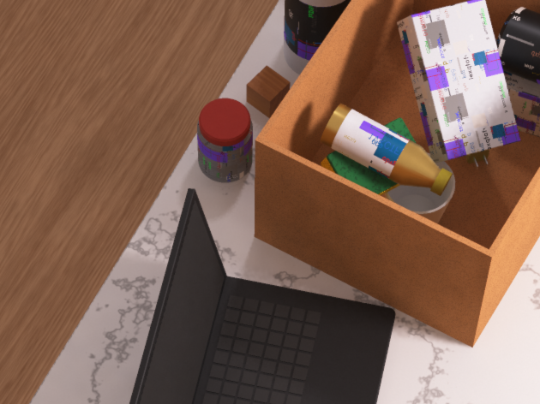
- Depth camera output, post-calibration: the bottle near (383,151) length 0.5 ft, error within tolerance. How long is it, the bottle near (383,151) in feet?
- 0.5 ft
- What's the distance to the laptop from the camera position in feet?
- 8 ft
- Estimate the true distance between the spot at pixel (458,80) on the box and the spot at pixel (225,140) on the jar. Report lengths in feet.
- 0.9 ft
